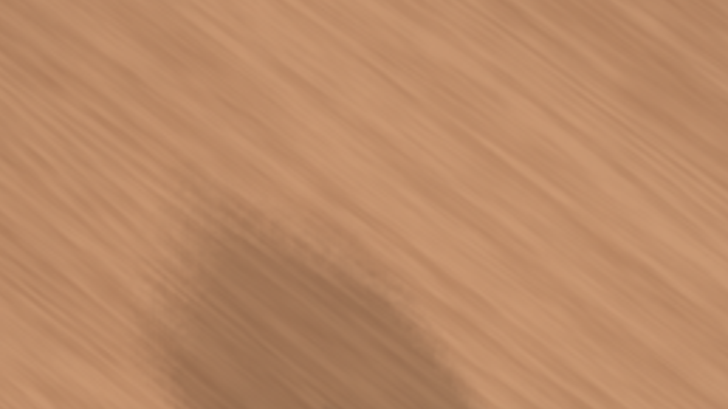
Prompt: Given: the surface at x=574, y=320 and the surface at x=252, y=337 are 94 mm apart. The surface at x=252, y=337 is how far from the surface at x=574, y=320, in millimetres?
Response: 94 mm

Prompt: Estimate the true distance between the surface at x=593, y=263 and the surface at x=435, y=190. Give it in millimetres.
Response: 46 mm

